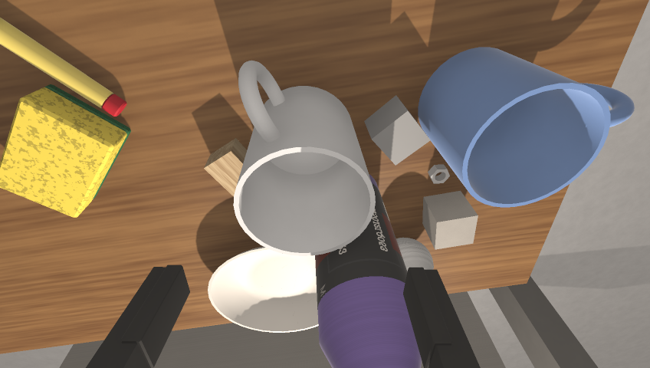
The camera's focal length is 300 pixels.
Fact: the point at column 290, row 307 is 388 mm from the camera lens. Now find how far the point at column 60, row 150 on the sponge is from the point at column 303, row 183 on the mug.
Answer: 181 mm
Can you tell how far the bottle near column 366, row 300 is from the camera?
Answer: 168 mm
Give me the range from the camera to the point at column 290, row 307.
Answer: 388 mm
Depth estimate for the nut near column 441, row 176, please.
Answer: 288 mm
